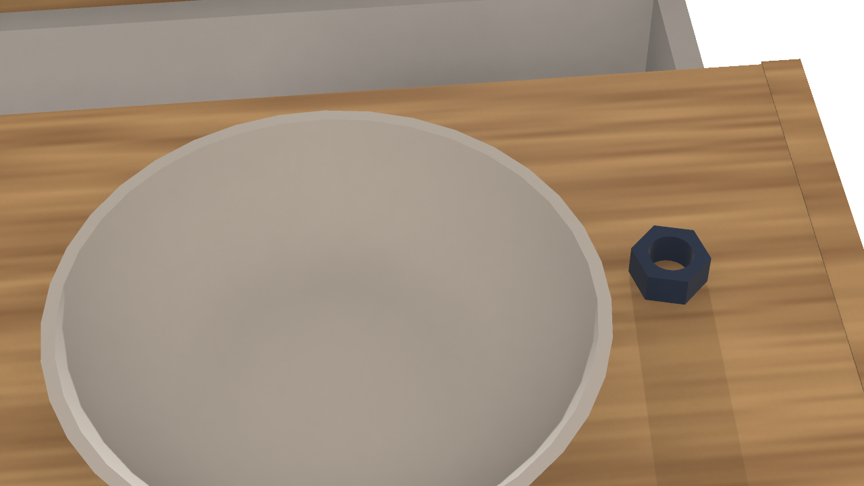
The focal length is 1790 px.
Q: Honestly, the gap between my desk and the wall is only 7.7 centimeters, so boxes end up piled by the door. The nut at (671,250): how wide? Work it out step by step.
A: Depth ≈ 41.3 cm
Opposite edges: (629, 260), (708, 269)
Apparent size = √((708 - 629)² + (269 - 260)²) = 80 px
Real size = depth · apparent size / focal length = 41.3 · 80 / 1790 = 1.8 cm
